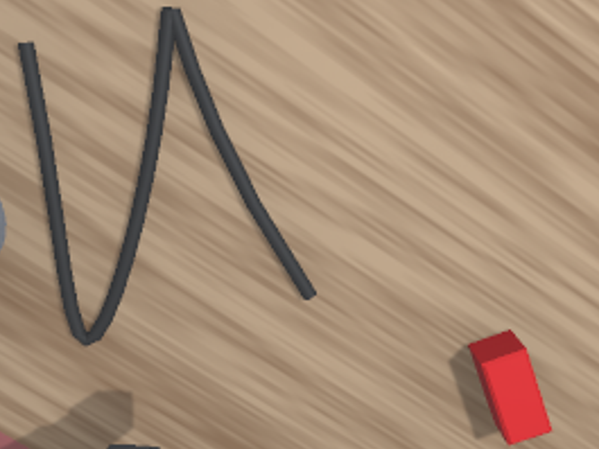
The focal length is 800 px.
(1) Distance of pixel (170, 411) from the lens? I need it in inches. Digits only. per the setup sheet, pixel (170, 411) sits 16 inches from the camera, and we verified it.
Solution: 16
